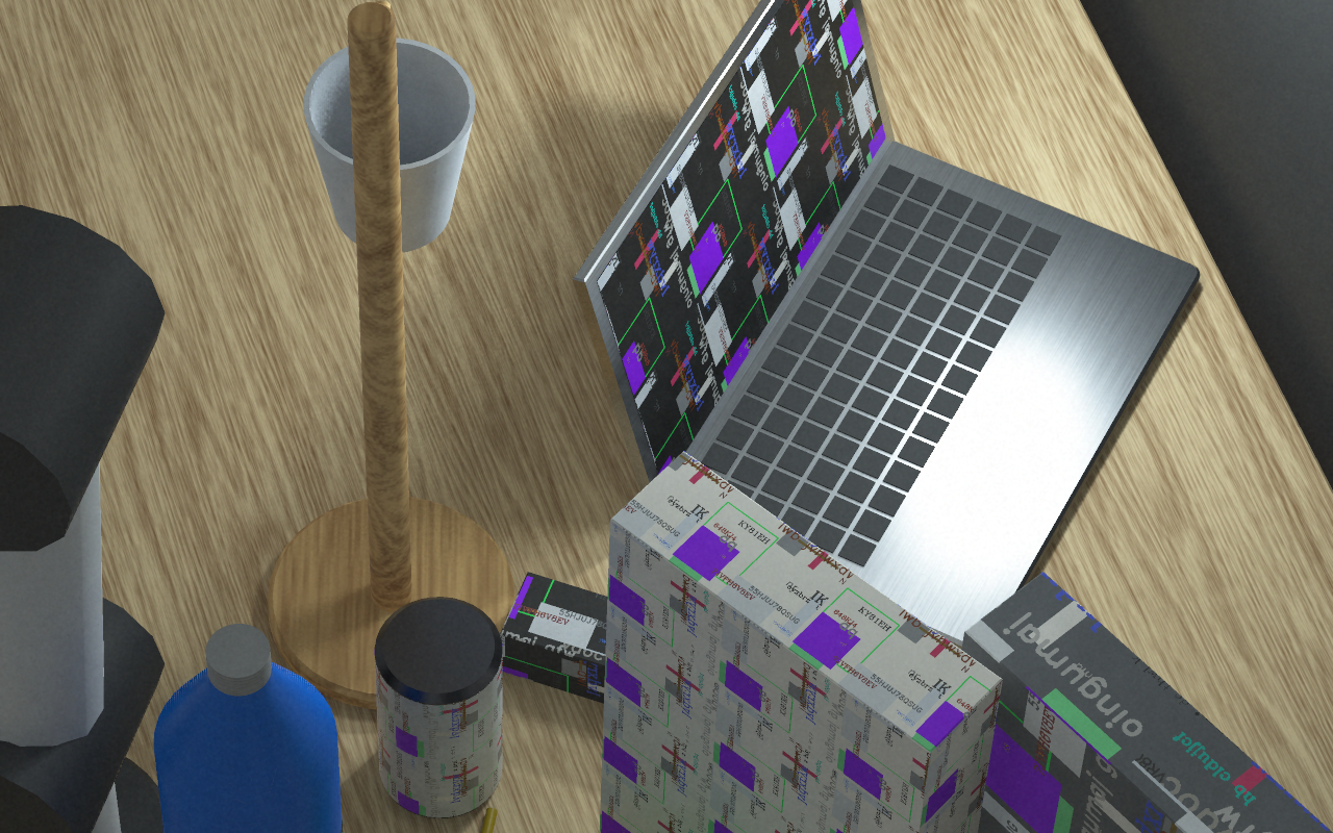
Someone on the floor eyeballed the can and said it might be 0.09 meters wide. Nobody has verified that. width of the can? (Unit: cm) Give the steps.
Distance ≈ 239.8 cm
Edge pixels: (377, 707), (502, 707)
Span in pixels = 502 - 377 = 125 px
Focal length ≈ 4620 px
True span = distance × span in pixels / focal length = 239.8 × 125 / 4620 = 6.5 cm
